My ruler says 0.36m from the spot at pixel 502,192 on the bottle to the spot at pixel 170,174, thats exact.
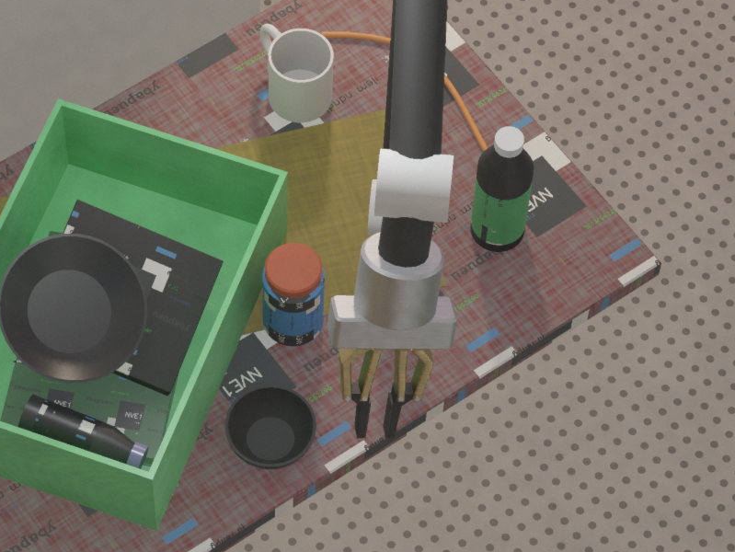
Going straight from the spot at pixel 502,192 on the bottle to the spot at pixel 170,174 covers 0.36m.
